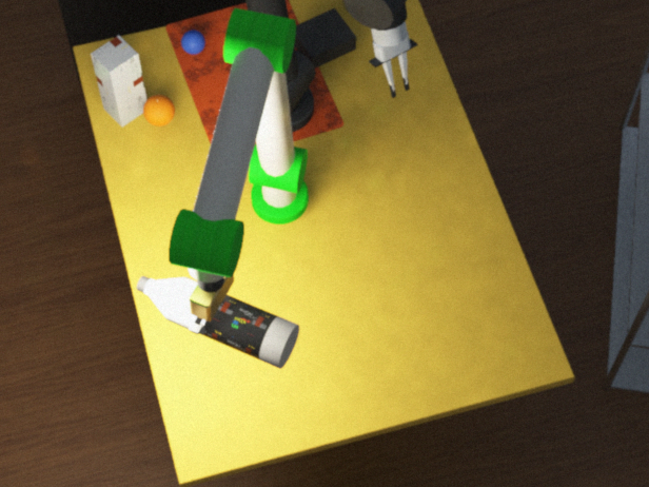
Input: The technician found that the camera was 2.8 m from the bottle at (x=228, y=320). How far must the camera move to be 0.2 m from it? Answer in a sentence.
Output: That would be 2.6 m.
